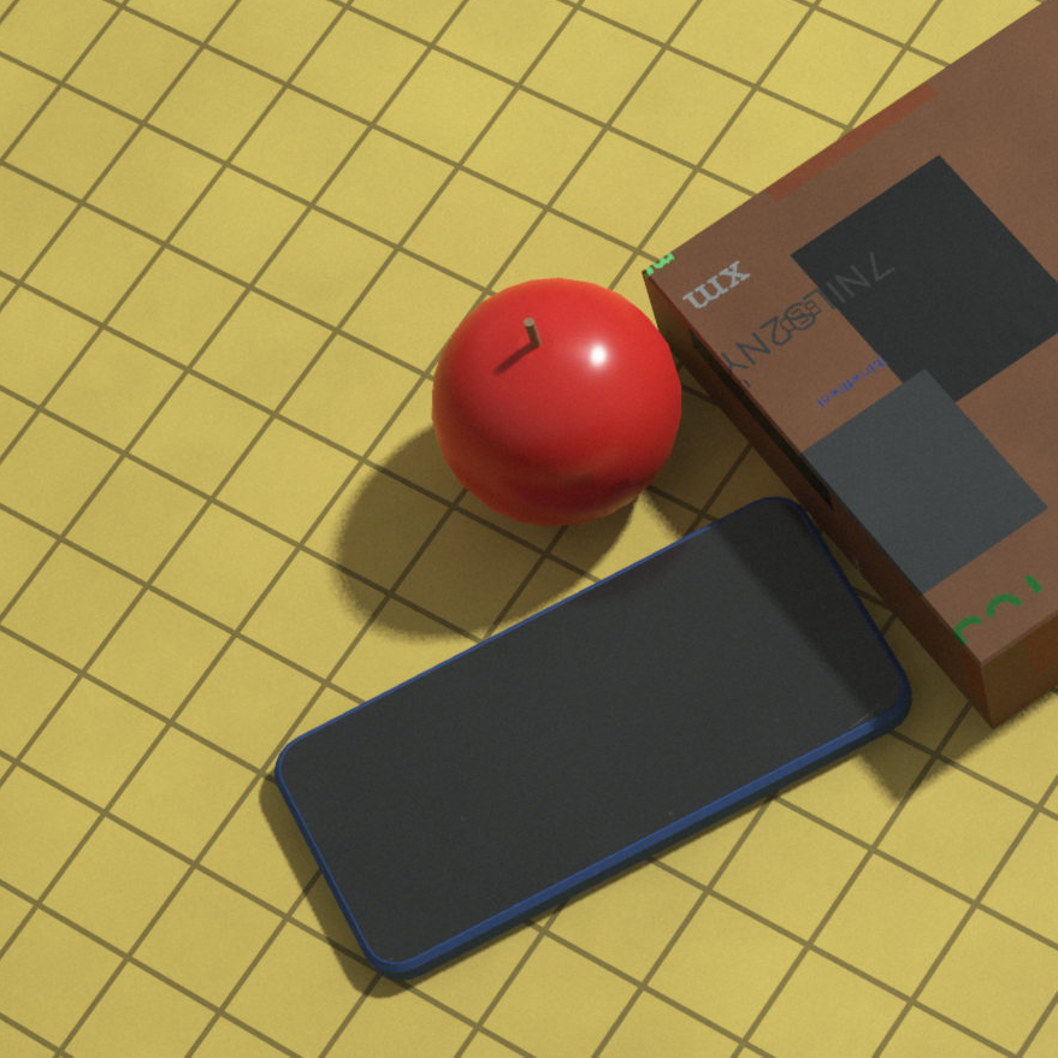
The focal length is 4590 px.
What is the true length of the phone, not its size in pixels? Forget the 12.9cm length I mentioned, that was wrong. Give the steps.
Distance ~ 111.4 cm
Edge pixels: (322, 875), (858, 598)
Span in pixels = sqrt((858 - 322)**2 + (875 - 598)**2) = 603 px
Real span = distance * span in pixels / focal length = 111.4 * 603 / 4590 = 14.6 cm
